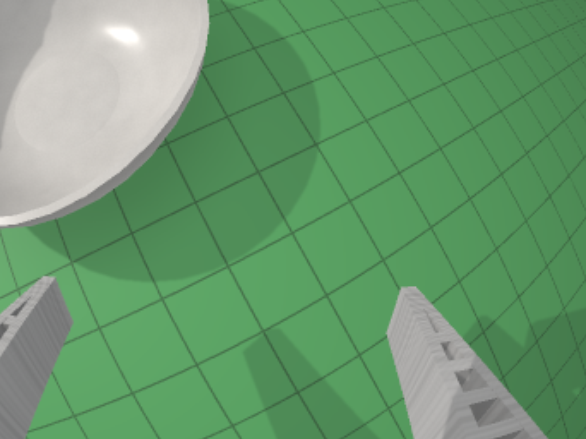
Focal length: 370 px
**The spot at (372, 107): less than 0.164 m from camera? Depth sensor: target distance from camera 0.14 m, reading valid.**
yes

